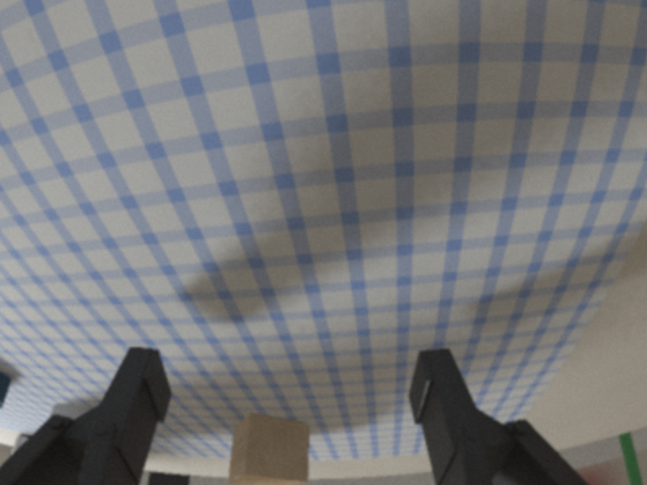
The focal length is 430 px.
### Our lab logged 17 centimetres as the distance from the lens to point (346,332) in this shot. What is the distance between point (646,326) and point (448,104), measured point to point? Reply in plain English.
I get 17.9 centimetres.

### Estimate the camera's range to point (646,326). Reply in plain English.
That's 17.9 centimetres.

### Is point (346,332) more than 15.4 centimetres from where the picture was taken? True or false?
true

